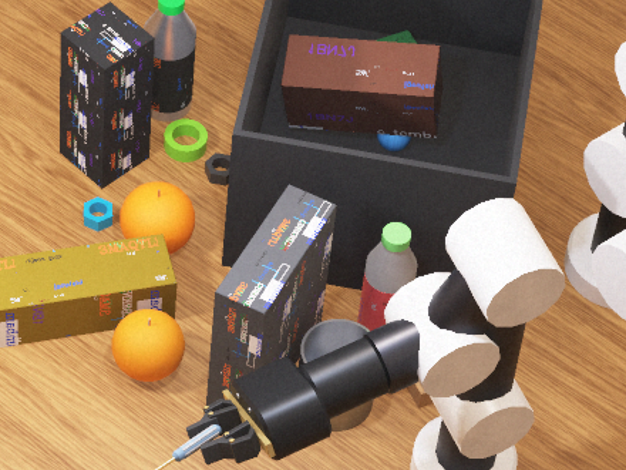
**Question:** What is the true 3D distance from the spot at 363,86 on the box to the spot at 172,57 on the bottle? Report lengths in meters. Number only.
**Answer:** 0.22

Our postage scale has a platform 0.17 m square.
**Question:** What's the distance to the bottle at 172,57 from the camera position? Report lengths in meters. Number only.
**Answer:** 2.86

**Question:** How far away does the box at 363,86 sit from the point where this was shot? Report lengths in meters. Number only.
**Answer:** 2.83

